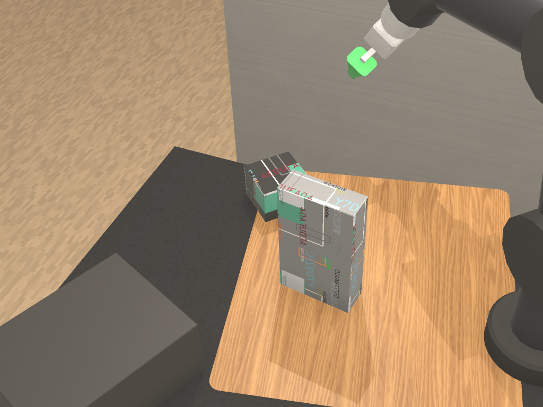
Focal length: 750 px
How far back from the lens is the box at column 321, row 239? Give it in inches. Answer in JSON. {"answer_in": 33.9}
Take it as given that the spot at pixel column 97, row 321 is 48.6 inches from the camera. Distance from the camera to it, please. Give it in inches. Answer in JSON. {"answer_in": 48.6}
